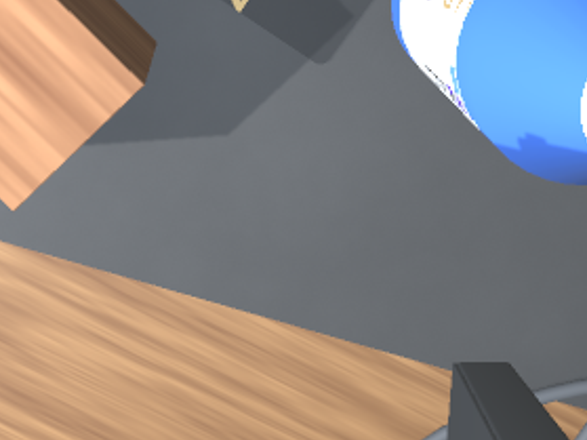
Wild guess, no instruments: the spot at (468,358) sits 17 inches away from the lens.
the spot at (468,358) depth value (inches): 14.7
